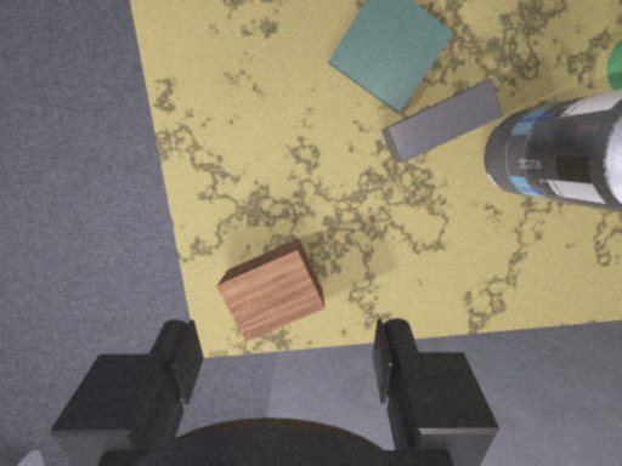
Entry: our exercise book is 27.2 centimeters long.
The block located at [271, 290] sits 25.6 centimeters from the camera.
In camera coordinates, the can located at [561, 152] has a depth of 18.7 centimeters.
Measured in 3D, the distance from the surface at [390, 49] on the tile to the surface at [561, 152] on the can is 13.6 centimeters.
